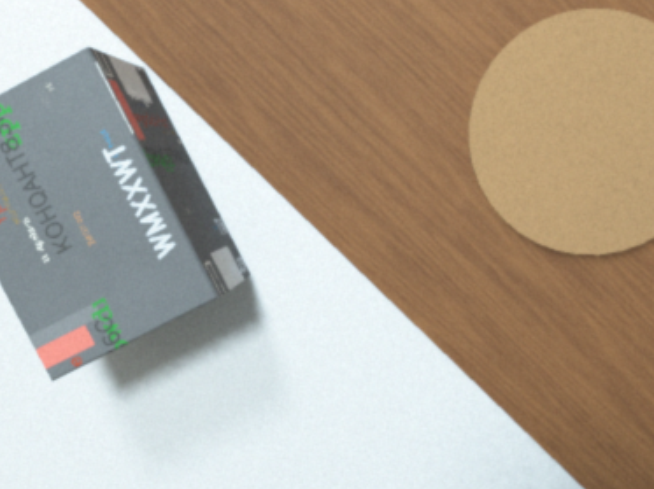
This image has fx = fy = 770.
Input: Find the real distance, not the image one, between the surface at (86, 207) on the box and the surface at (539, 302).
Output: 17.7 centimetres
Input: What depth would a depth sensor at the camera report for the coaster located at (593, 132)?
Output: 29.8 centimetres
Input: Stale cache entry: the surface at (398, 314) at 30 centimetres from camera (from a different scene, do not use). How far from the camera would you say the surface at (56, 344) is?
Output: 27.1 centimetres
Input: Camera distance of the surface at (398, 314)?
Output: 31.8 centimetres
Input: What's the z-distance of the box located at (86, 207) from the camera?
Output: 26.5 centimetres
